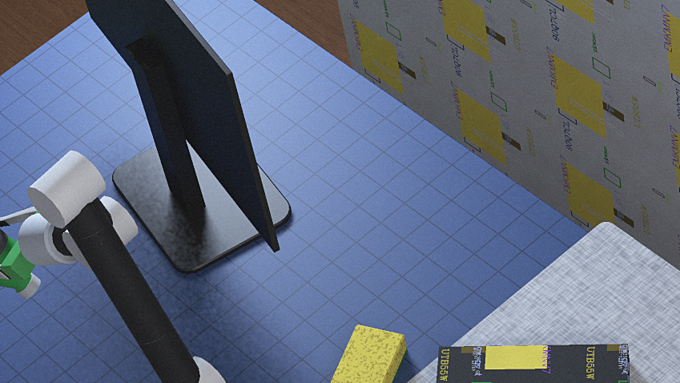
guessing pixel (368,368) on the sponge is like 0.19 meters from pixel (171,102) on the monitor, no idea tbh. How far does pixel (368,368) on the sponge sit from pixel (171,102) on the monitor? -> Looks like 0.41 meters.
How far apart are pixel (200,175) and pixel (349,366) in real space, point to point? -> It's about 0.4 meters.
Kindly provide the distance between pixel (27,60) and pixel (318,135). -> The distance is about 0.45 meters.
